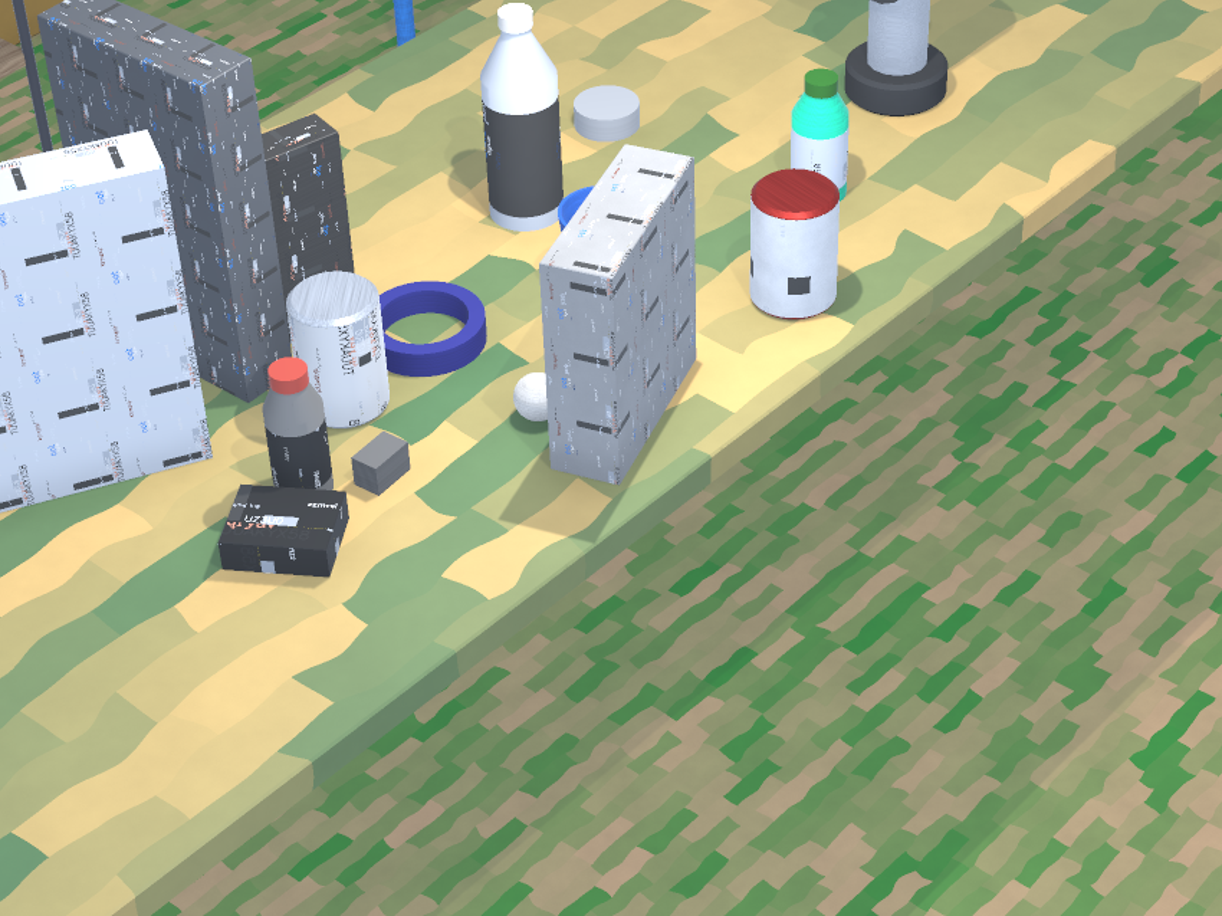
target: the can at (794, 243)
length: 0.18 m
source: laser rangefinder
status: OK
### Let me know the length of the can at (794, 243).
0.18 m.

